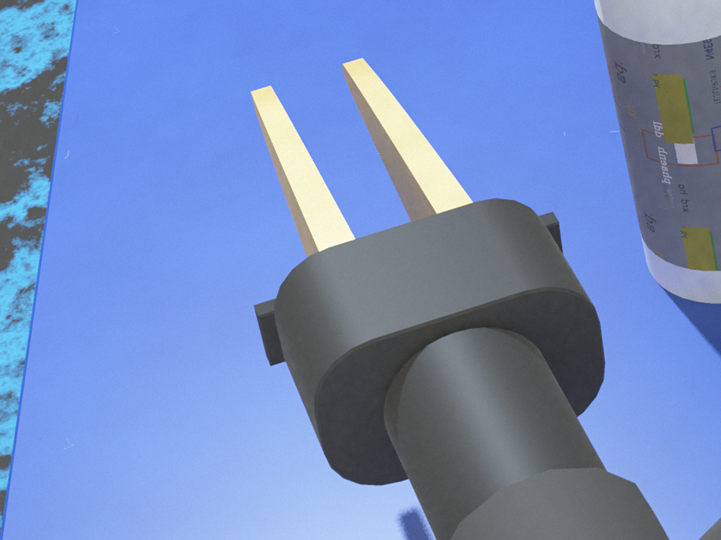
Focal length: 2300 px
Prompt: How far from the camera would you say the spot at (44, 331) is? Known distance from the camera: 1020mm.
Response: 1020mm

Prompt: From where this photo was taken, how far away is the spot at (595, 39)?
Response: 1091mm

